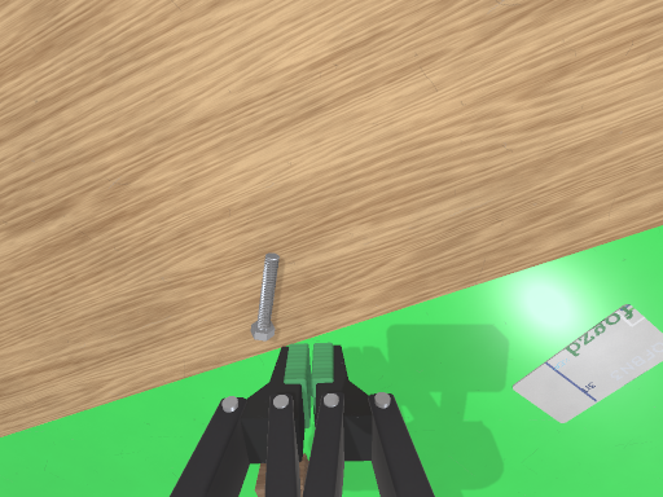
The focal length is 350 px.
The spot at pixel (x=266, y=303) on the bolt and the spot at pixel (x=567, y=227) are 168 mm apart.
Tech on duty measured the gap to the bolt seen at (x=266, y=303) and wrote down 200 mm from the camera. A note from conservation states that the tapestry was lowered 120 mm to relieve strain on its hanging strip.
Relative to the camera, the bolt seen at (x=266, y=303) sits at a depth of 200 mm.
